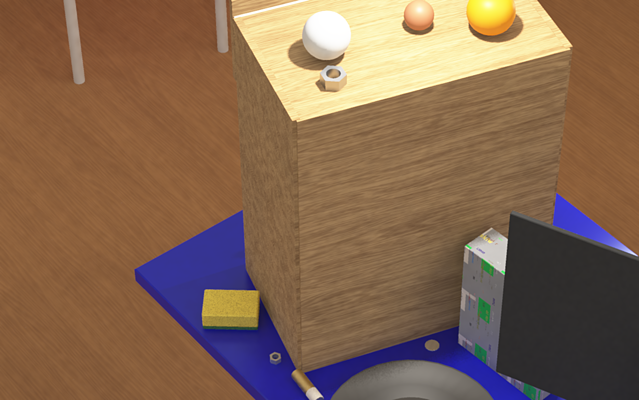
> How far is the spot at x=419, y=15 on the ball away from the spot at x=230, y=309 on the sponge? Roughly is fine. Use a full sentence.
The distance from the spot at x=419, y=15 on the ball to the spot at x=230, y=309 on the sponge is 59 cm.
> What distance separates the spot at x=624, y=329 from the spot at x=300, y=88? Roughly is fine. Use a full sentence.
Measured point to point, the spot at x=624, y=329 and the spot at x=300, y=88 are 55 cm apart.
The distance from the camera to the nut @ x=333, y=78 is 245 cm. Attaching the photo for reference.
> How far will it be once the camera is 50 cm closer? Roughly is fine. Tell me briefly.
It works out to 195 cm.
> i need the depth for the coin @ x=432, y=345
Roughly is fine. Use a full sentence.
The distance between the lens and the coin @ x=432, y=345 is 276 cm.
